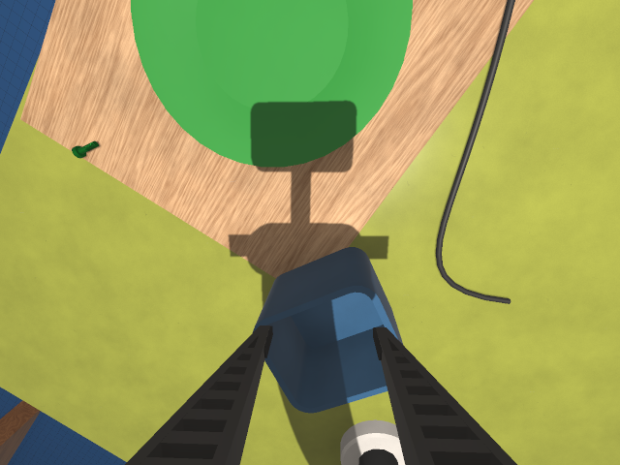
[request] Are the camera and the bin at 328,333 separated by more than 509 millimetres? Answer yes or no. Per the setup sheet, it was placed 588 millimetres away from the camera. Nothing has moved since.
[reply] yes
